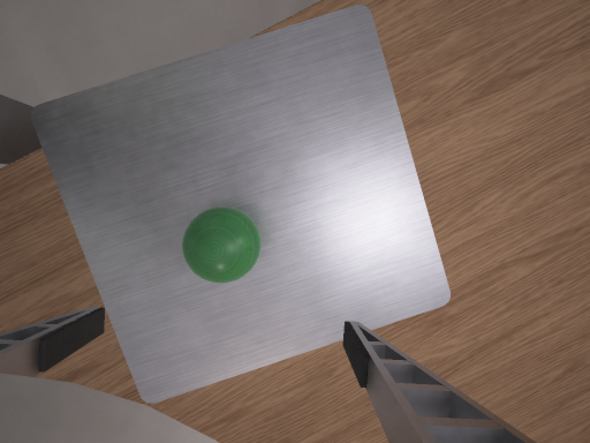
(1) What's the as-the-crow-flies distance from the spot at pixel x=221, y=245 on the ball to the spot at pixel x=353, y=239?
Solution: 14.7 centimetres
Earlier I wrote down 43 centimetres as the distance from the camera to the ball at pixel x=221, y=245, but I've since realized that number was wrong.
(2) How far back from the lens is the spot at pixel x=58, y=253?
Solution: 30 centimetres
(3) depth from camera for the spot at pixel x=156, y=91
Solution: 29.3 centimetres
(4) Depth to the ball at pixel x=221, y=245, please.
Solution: 23.6 centimetres
